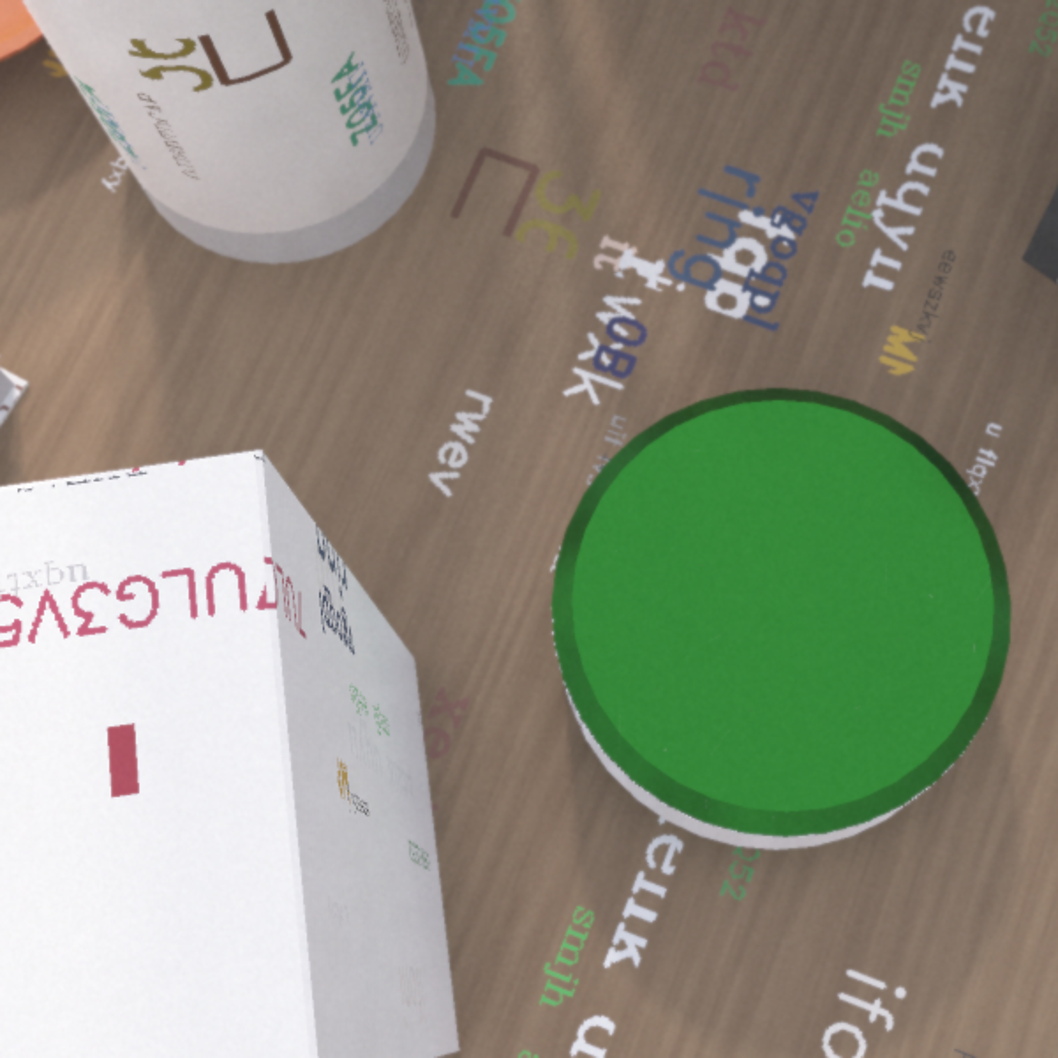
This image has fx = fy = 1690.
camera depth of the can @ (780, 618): 0.31 m
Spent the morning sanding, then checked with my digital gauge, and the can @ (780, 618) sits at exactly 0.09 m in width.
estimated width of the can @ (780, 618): 0.09 m
